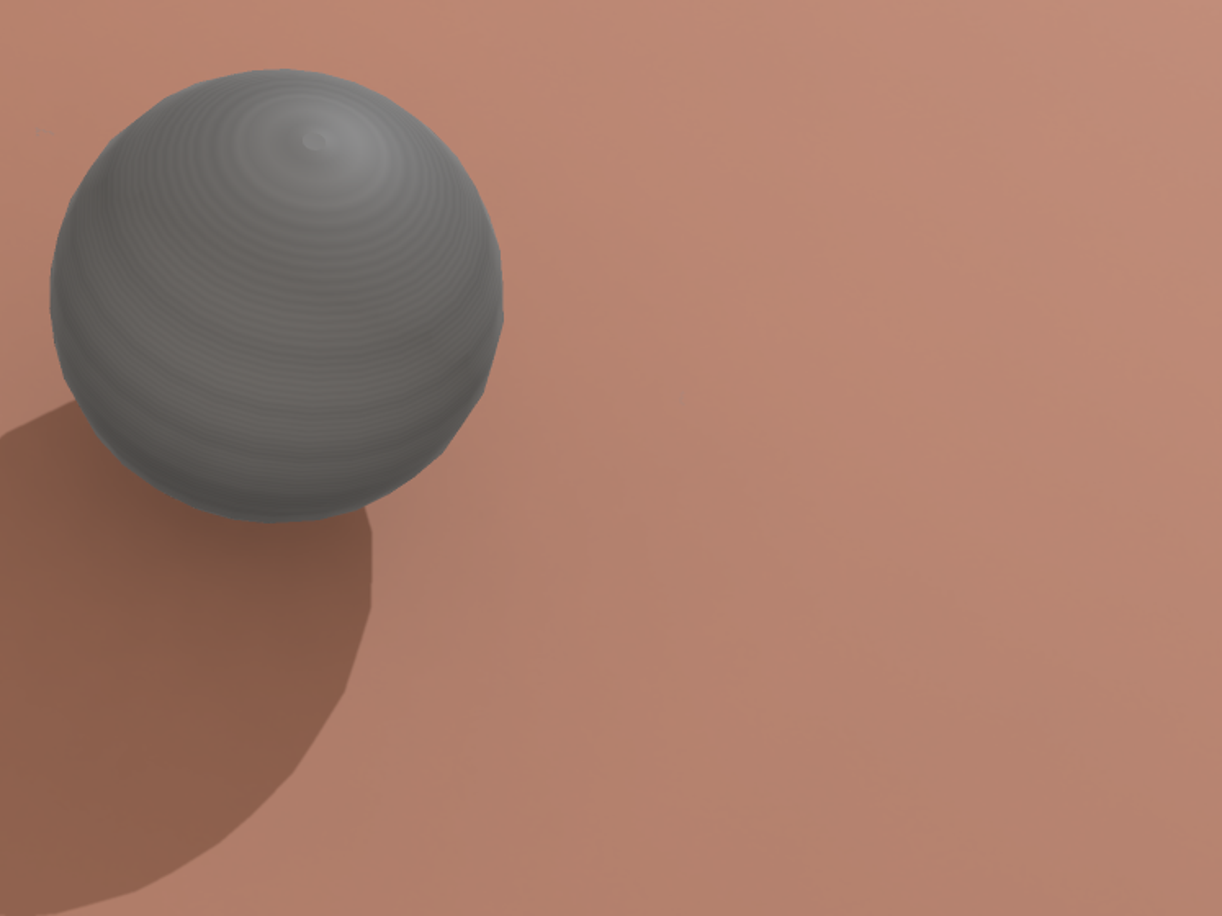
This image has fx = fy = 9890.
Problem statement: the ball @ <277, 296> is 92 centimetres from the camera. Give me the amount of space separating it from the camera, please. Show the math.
Distance from the camera ~ 92.0 cm (from the question)
Answer: 92.0 cm
